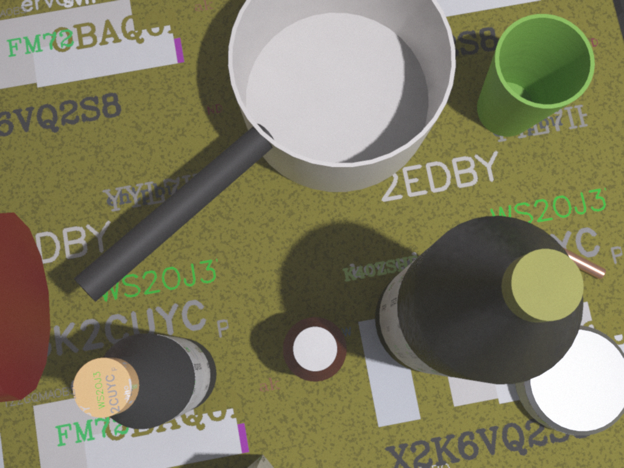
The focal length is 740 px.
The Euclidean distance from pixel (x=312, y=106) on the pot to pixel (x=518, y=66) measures 6.9 in.
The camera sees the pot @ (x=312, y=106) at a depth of 25.1 in.
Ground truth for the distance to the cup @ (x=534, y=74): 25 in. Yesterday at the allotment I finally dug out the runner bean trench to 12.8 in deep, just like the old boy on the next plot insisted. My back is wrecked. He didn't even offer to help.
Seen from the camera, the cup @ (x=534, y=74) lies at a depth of 25 in.
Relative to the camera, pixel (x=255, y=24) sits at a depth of 24.2 in.
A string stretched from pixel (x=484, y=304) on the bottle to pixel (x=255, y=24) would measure 14.2 in.
